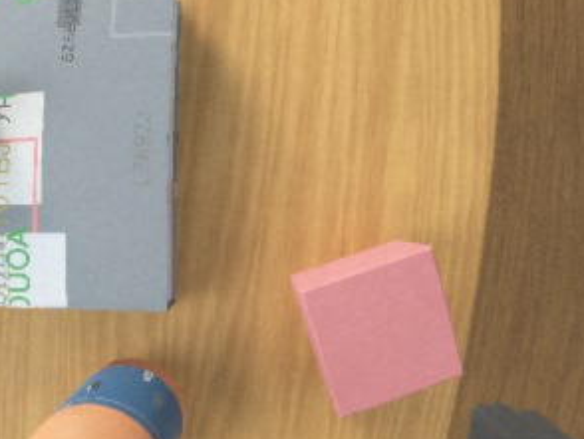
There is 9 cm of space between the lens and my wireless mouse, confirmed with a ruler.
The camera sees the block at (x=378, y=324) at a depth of 21.1 cm.
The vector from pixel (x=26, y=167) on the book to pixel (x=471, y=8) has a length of 24.8 cm.
